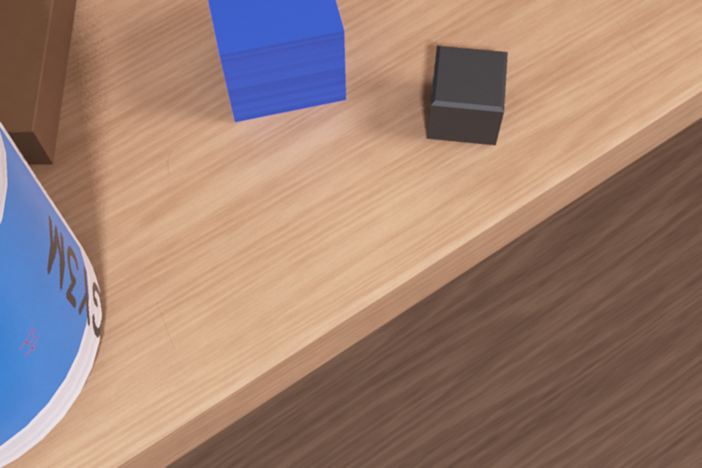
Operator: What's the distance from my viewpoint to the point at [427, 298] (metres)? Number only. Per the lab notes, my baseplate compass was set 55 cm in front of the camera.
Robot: 1.237
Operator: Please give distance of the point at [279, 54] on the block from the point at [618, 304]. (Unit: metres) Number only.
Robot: 1.035
